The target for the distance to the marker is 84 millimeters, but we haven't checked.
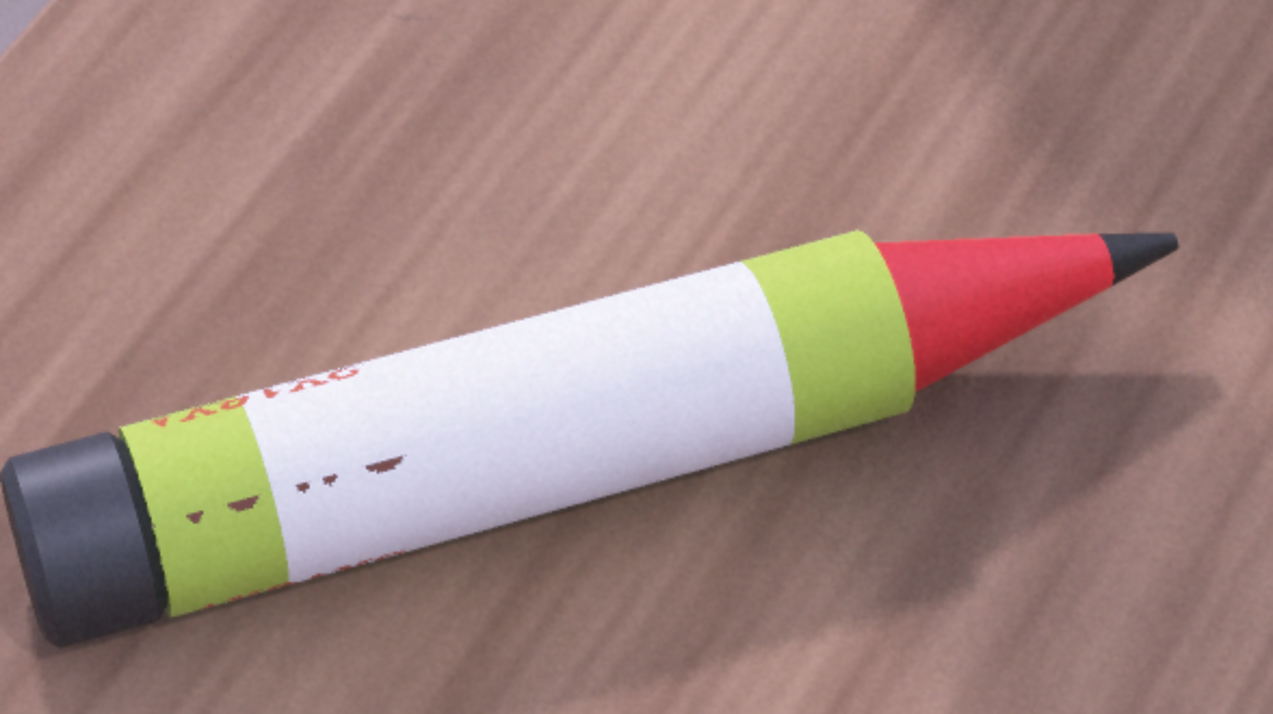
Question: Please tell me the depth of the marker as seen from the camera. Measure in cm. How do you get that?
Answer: True size ≈ 1.5 cm
Endpoints: (573, 308), (622, 489)
Size in the image = √((622 − 573)² + (489 − 308)²) = 188 px
Focal length ≈ 4020 px
Distance = focal length × true size ÷ size in the image = 4020 × 1.5 ÷ 188 = 32.1 cm
